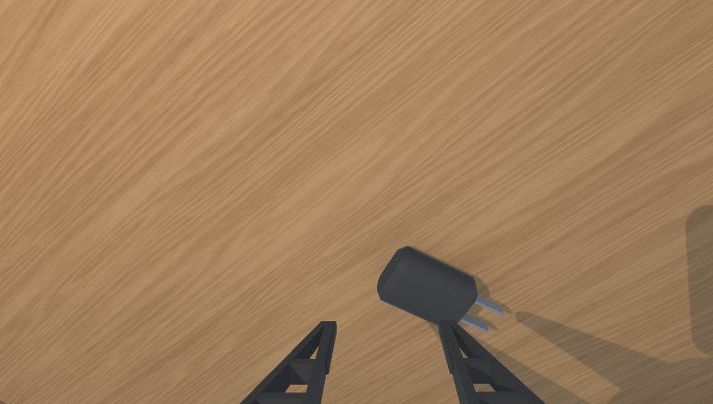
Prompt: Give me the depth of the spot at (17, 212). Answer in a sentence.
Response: The spot at (17, 212) is at a depth of 234mm.

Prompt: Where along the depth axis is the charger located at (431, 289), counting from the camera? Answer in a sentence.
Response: The charger located at (431, 289) has a depth from the camera of 217mm.

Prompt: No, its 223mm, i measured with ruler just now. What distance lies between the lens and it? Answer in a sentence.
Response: The charger located at (431, 289) is at a depth of 223mm.

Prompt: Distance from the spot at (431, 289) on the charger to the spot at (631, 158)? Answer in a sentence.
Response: From the spot at (431, 289) on the charger to the spot at (631, 158) it is 106mm.

